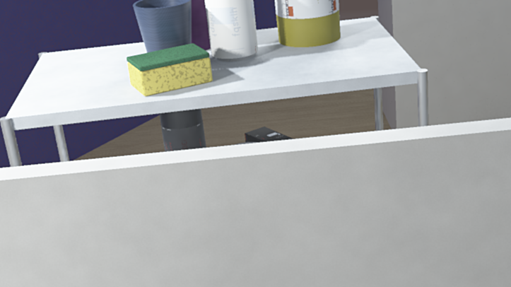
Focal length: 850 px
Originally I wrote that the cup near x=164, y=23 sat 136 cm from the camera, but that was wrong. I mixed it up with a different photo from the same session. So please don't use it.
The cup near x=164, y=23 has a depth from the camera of 108 cm.
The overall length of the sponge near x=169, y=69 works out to 10 cm.
